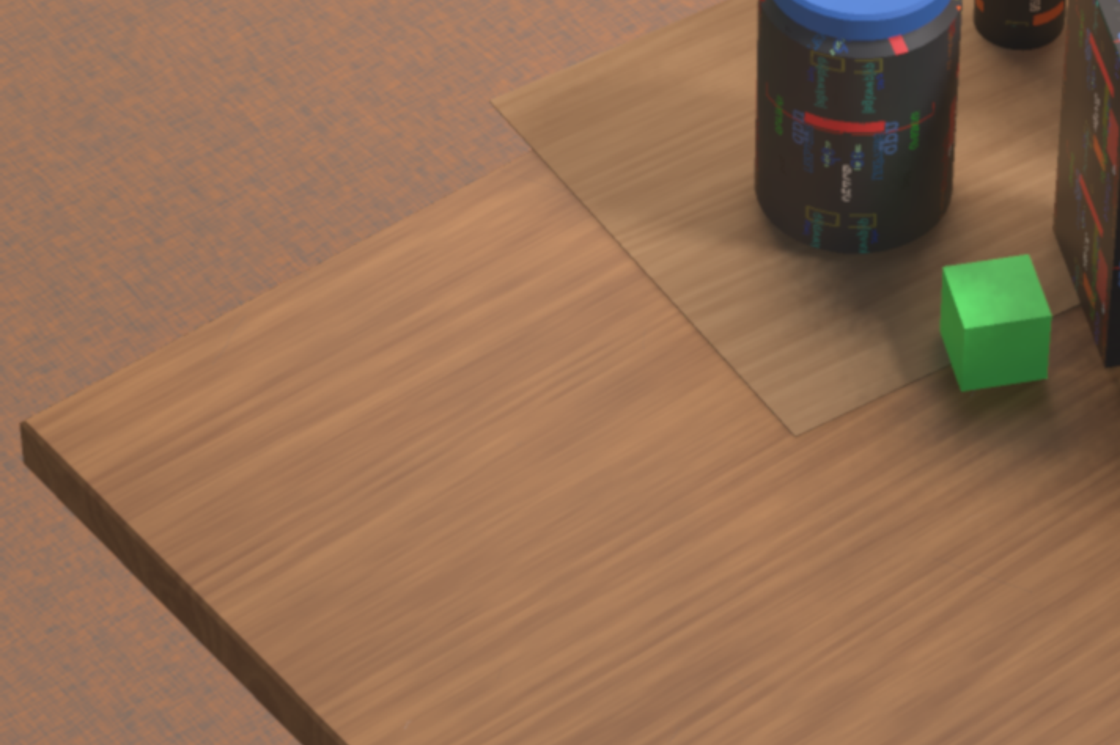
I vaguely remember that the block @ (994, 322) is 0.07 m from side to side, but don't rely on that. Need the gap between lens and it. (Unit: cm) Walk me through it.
Actual size: about 4.9 cm
Edge pixels: (941, 330), (1050, 314)
Size in the image = sqrt((1050 - 941)^2 + (330 - 314)^2) = 110 px
Focal length: about 5800 px
Depth = focal length * actual size / size in the image = 5800 * 4.9 / 110 = 258.4 cm
